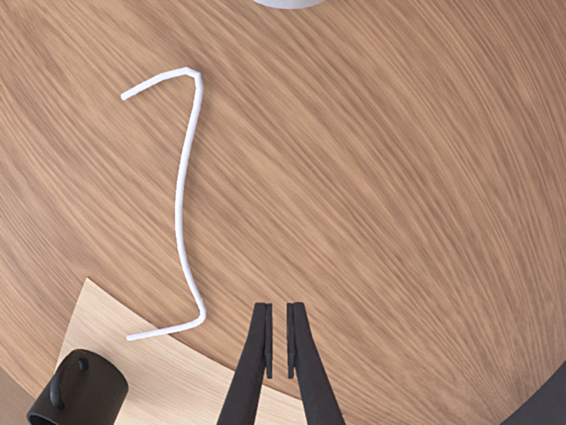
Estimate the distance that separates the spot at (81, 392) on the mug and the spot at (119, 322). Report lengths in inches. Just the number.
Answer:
3.3
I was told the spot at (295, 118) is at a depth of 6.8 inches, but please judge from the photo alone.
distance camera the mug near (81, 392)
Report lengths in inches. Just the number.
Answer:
7
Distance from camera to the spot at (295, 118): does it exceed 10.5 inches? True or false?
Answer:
False.
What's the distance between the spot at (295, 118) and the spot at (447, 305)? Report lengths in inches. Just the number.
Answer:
8.9
